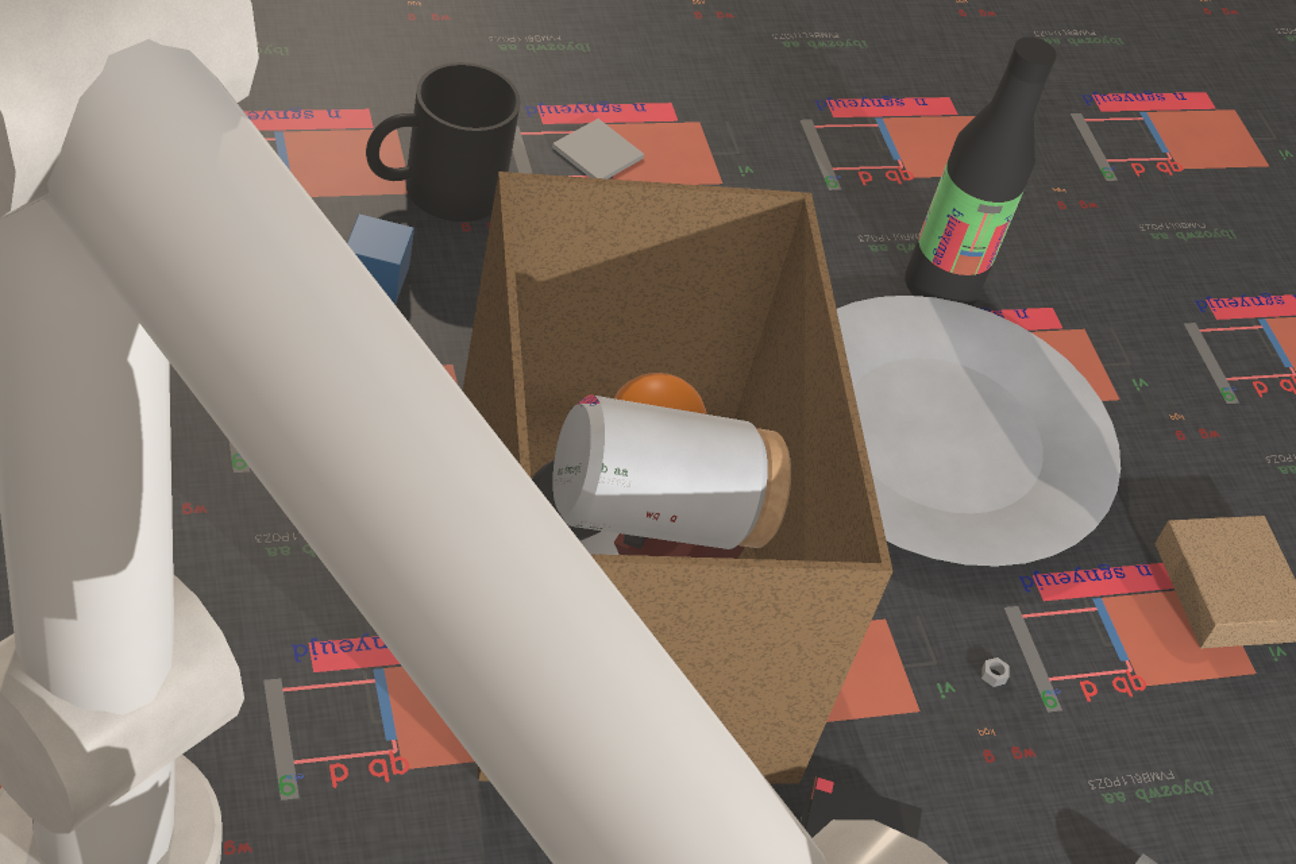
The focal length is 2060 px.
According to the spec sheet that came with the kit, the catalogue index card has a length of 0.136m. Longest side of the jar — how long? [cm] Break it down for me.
Depth ~ 118.4 cm
Opposite edges: (554, 456), (788, 491)
Size in the image = sqrt((788 - 554)**2 + (491 - 456)**2) = 237 px
Physical size = depth * size in the image / focal length = 118.4 * 237 / 2060 = 13.6 cm
